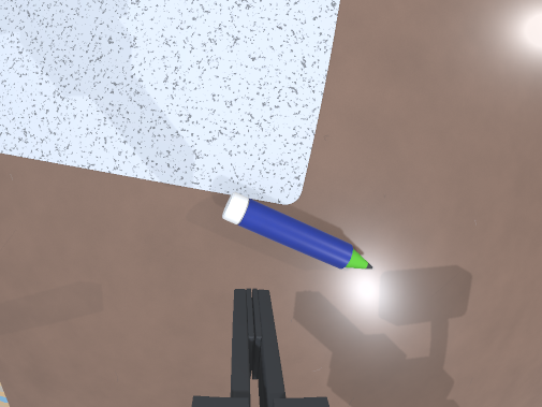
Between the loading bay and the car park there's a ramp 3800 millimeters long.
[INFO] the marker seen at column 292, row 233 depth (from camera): 220 millimeters
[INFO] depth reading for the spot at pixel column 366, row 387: 292 millimeters
